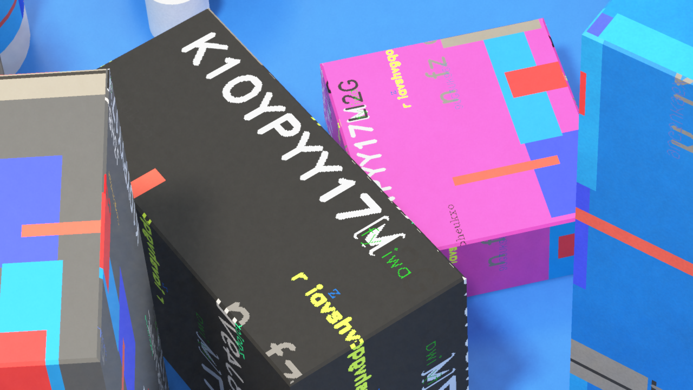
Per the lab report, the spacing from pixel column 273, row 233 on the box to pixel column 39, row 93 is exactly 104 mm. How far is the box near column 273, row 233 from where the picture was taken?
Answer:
724 mm
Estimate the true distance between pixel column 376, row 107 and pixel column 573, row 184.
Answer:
72 mm
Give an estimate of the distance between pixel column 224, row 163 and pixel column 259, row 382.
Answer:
69 mm
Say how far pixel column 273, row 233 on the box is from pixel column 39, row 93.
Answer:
104 mm
